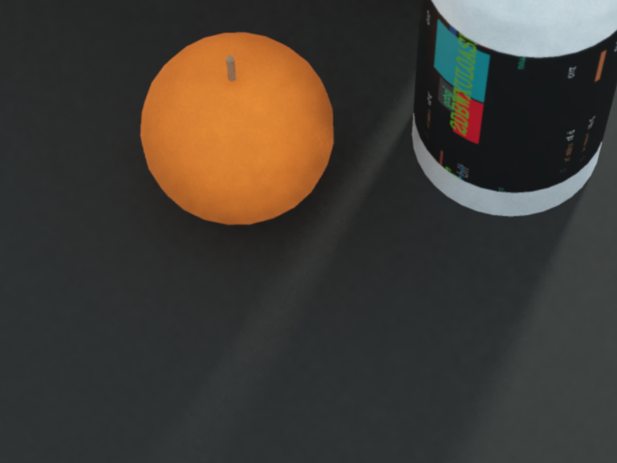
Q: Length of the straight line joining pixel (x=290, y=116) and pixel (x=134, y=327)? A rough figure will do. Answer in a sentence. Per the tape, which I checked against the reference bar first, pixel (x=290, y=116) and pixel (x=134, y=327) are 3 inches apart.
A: I get 3 inches.
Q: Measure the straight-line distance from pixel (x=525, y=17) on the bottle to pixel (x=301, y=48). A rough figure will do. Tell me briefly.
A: Straight line: 5 inches.
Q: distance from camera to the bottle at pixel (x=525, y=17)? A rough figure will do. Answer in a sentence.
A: It's 15 inches away.
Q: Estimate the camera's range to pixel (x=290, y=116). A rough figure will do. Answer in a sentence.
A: It's 17 inches away.
